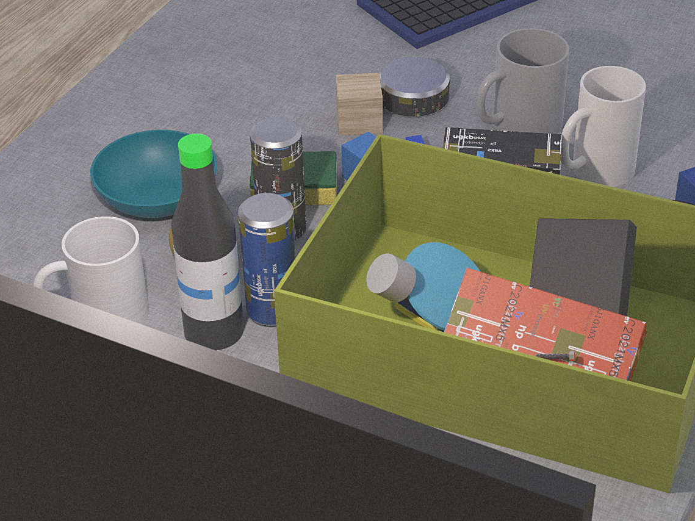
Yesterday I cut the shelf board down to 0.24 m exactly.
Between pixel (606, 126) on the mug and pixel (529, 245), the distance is 0.17 m.
